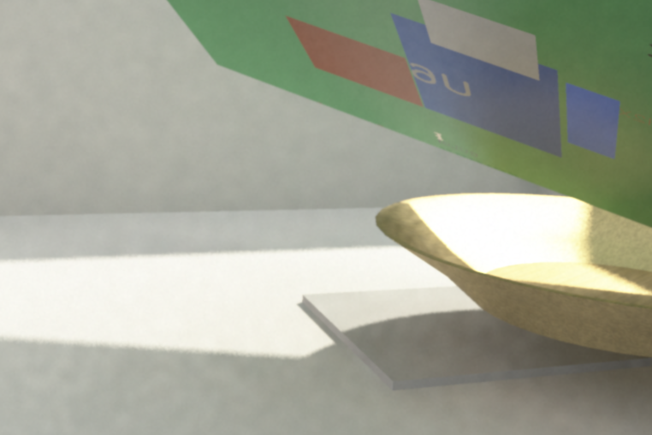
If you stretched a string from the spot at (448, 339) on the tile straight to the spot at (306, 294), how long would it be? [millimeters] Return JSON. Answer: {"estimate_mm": 75}
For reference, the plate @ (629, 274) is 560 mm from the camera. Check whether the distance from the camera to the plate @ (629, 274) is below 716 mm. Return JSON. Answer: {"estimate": true}
